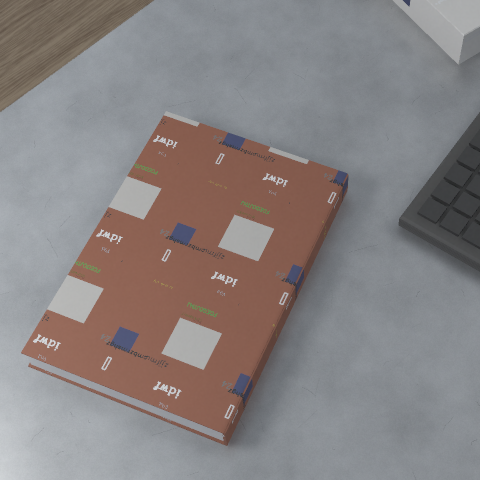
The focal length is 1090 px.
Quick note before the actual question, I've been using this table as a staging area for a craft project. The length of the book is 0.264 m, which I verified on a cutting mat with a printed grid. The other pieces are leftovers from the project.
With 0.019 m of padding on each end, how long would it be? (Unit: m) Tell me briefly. That comes to 0.302 m.
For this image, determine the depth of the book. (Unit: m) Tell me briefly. The book sits 0.918 m from the camera.
